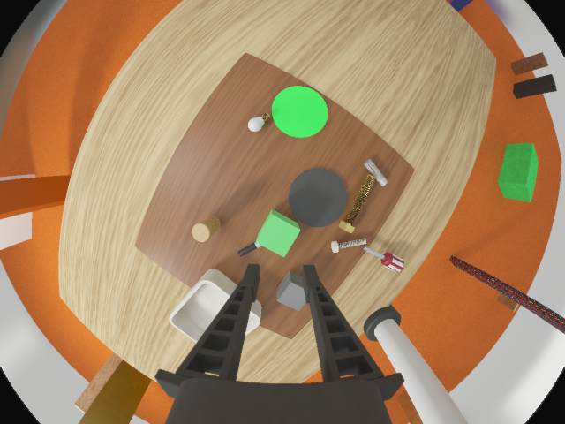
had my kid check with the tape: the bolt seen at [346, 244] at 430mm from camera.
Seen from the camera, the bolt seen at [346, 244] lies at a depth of 430mm.
